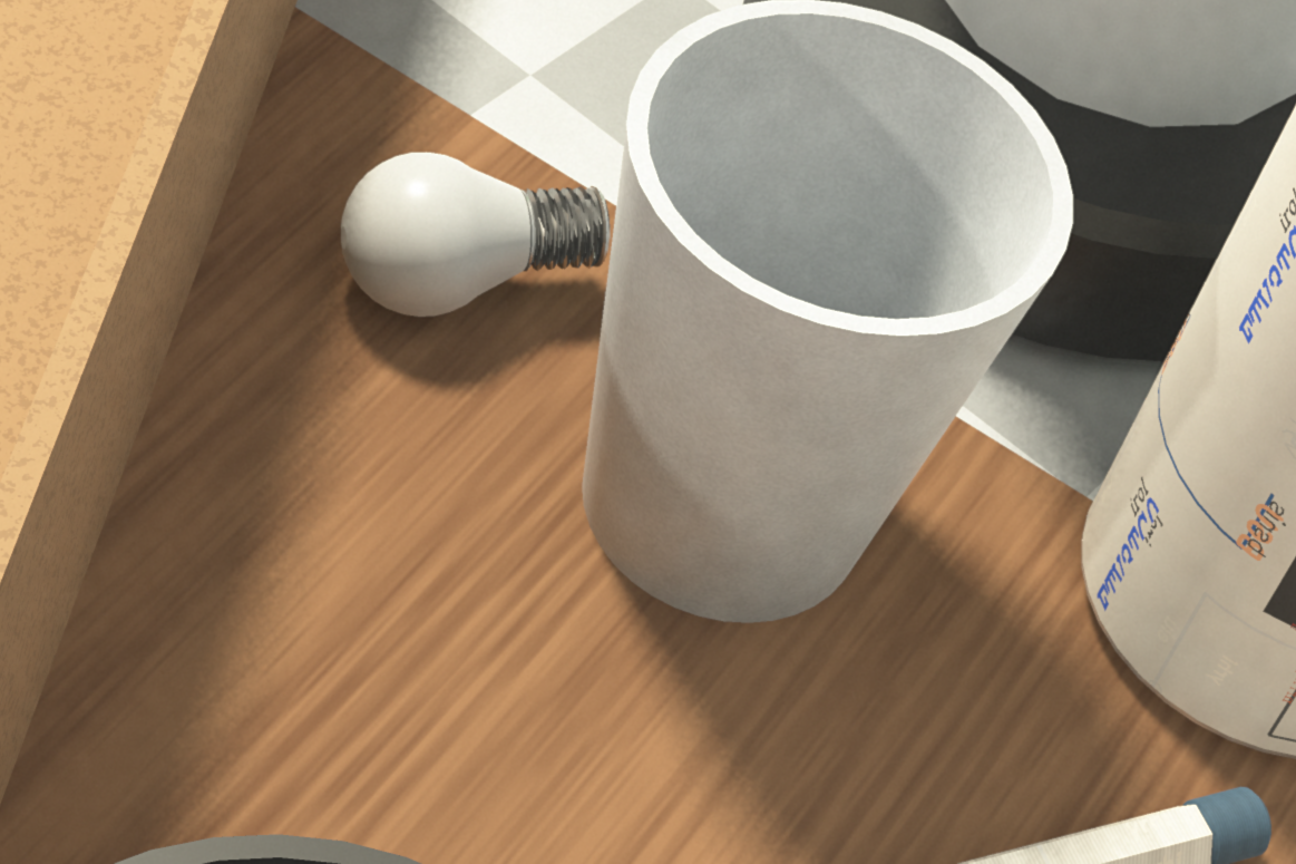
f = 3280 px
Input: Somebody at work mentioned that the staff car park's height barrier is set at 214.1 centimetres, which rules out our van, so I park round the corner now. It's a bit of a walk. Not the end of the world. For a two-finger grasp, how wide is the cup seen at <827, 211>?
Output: 6 centimetres.
